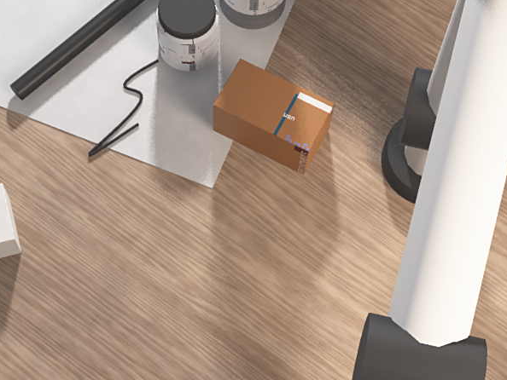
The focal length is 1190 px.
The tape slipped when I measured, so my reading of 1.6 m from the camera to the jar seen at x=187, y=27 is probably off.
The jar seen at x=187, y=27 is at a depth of 1.44 m.
